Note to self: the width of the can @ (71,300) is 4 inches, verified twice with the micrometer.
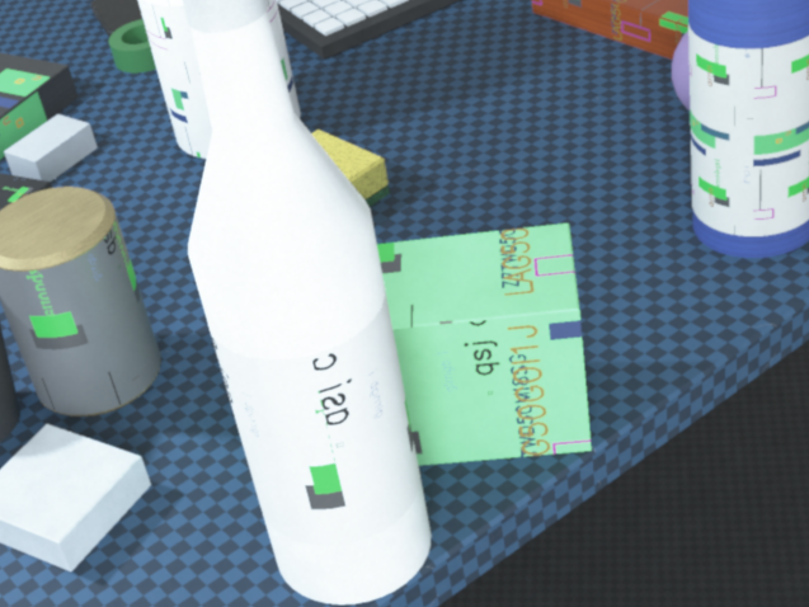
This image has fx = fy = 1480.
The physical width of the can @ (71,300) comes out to 4 inches.
